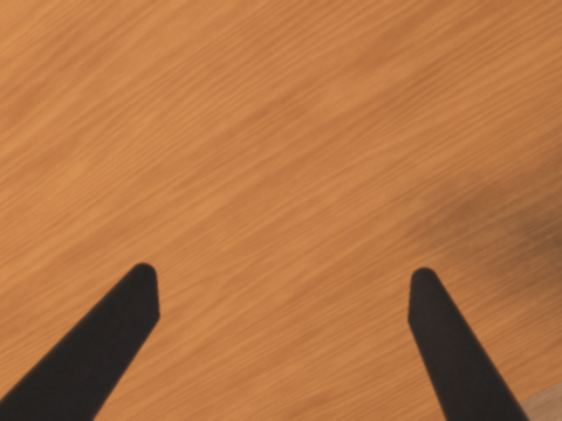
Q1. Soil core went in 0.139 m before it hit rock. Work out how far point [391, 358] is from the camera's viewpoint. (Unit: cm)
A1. approximately 38.4 centimetres

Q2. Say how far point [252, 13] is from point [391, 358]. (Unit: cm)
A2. approximately 28.9 centimetres

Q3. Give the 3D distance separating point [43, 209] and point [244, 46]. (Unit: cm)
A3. approximately 19.6 centimetres

